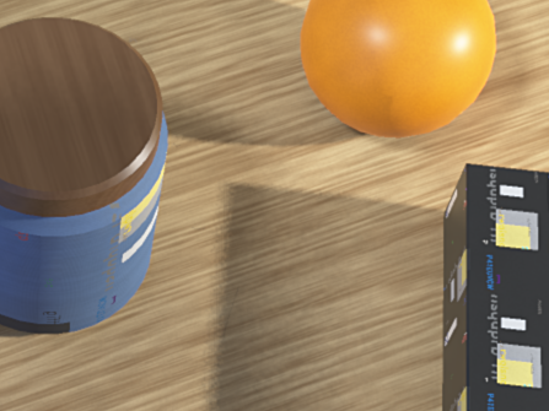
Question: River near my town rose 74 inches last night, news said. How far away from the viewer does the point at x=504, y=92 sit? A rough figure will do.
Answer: 28 inches.

